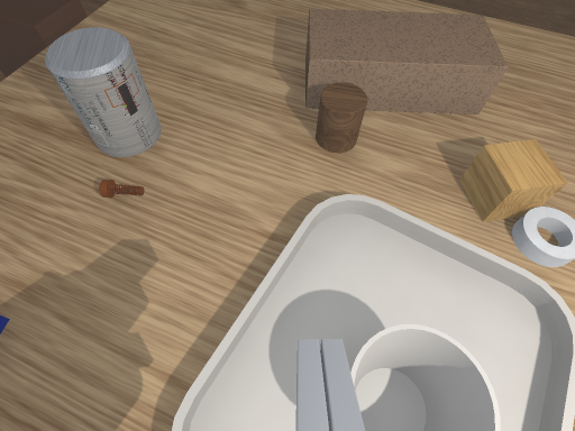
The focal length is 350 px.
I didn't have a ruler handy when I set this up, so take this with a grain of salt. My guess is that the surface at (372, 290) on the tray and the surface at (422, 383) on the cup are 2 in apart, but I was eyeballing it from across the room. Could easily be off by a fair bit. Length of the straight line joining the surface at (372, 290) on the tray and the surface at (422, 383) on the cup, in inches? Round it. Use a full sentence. As the crow flies, the surface at (372, 290) on the tray to the surface at (422, 383) on the cup is 3 in.
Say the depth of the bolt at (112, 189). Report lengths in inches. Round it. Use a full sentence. The bolt at (112, 189) sits 14 in from the camera.
